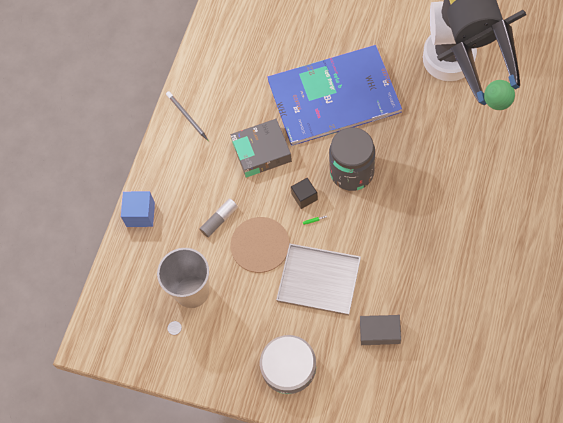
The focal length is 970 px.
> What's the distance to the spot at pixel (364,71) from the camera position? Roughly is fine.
1.7 meters.
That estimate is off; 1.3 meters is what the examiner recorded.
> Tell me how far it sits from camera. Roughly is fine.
1.3 meters.
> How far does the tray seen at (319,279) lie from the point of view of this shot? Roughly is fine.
1.2 meters.
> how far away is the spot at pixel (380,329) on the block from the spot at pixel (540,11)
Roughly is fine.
0.5 meters.
